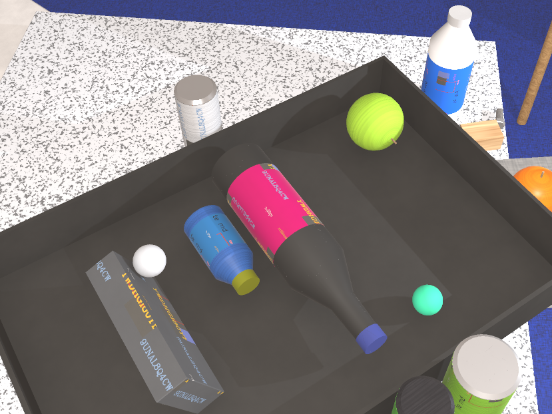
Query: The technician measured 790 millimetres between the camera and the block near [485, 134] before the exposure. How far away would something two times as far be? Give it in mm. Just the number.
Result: 1580
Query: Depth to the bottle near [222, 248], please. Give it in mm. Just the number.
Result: 681
